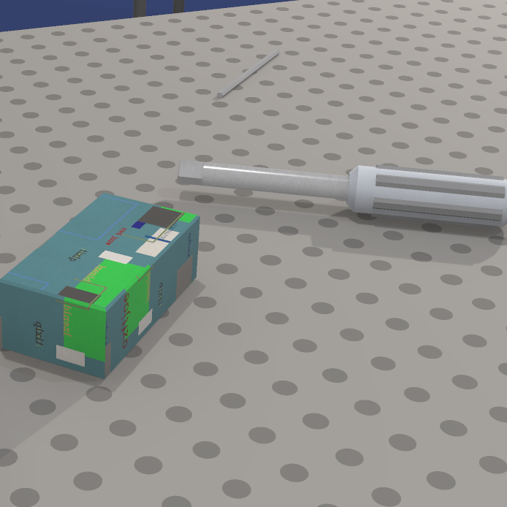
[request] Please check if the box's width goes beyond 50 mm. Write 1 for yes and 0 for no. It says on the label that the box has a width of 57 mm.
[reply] 1
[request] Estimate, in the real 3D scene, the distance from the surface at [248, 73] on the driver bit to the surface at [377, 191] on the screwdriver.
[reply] 212 mm
